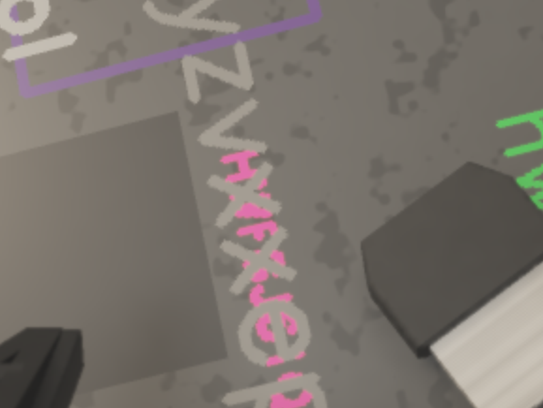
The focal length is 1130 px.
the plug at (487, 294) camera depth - 160mm
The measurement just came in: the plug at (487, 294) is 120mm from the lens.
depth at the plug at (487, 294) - 120mm
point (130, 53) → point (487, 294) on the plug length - 56mm
